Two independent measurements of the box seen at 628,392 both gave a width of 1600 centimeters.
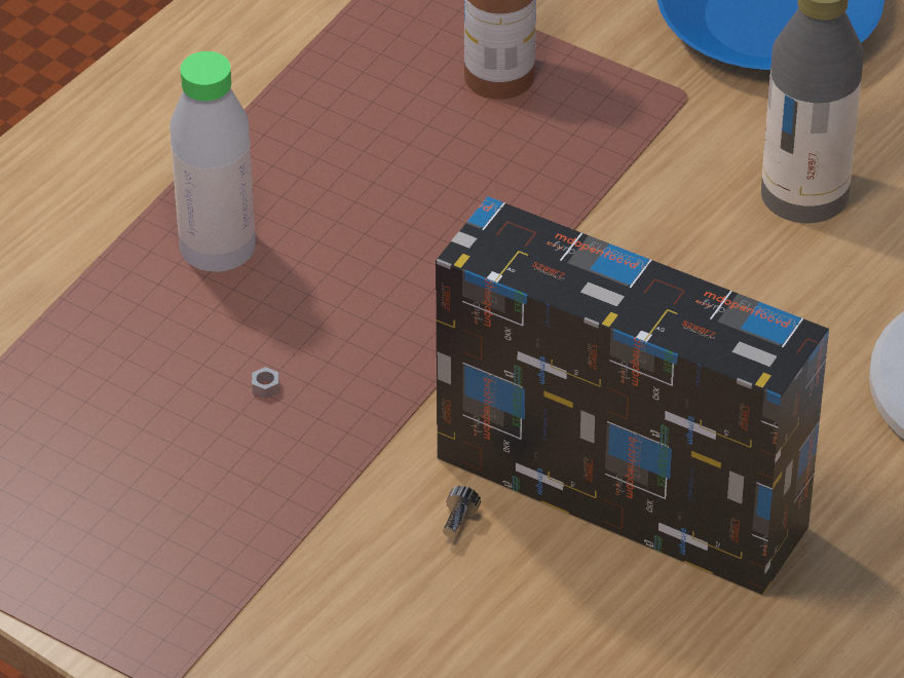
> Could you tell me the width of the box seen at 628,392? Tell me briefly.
That 1600 centimeters doesn't fit this picture. I'd estimate 23 centimeters.
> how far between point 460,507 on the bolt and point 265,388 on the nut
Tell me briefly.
Roughly 15 centimeters.
